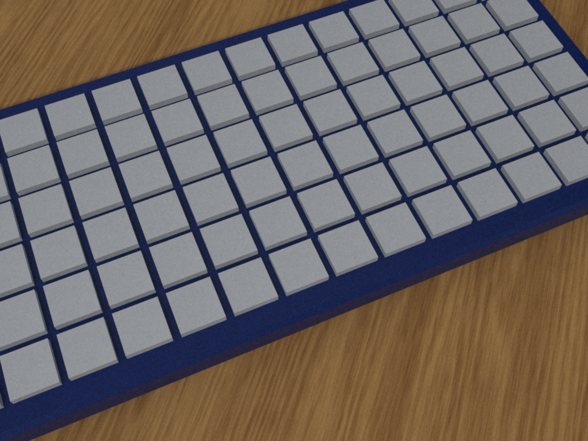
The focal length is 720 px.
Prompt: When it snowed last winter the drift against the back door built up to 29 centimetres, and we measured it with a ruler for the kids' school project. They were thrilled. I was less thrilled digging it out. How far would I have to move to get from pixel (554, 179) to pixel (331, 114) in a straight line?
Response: About 8.8 centimetres.

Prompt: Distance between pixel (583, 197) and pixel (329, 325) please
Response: About 10.6 centimetres.

